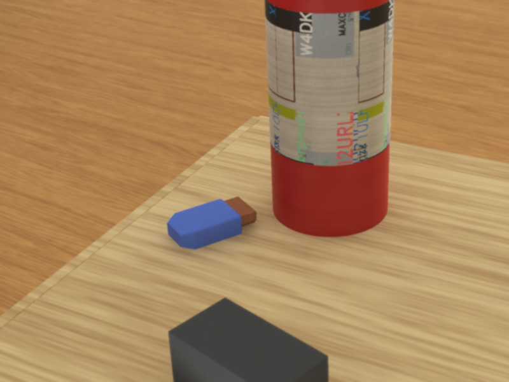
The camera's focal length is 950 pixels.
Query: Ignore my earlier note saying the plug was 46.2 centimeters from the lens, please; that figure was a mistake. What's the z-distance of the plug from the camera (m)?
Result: 0.469
